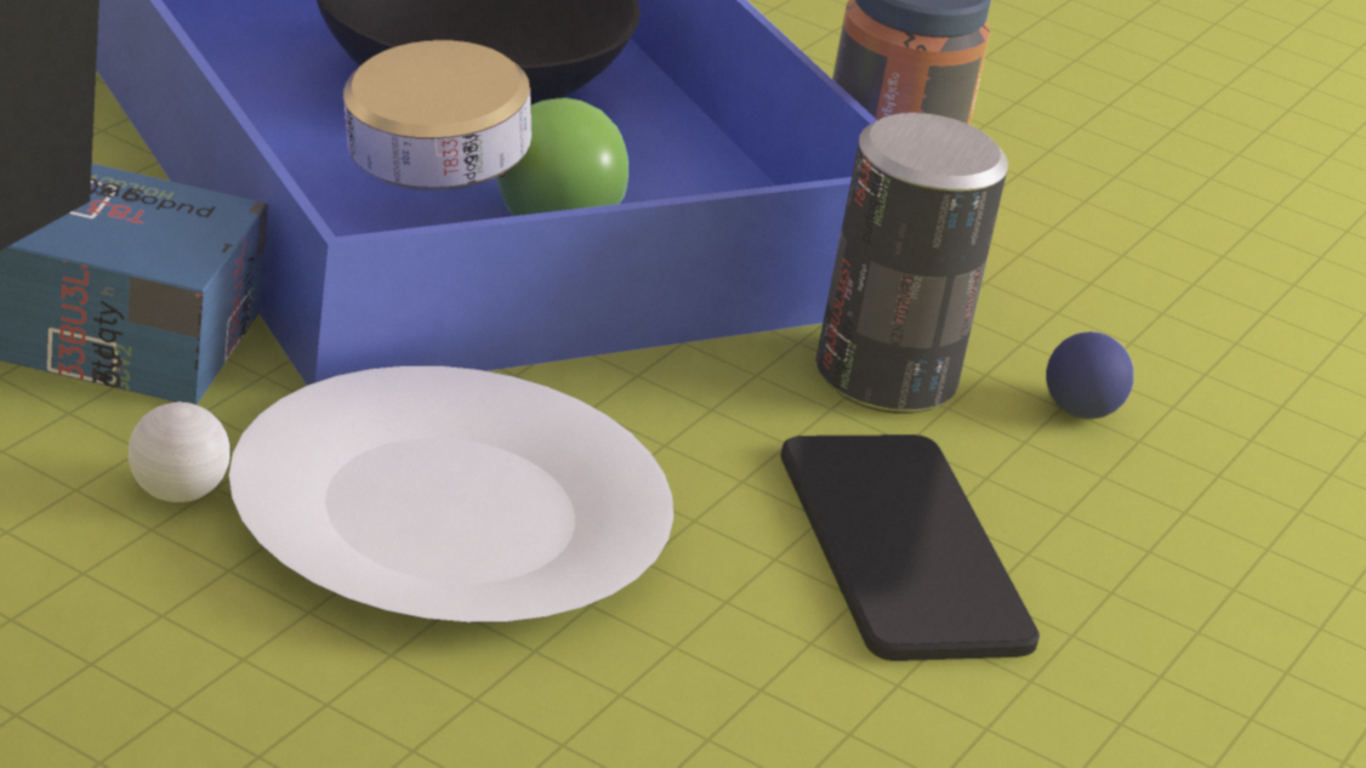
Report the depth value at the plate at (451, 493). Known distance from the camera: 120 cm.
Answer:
120 cm
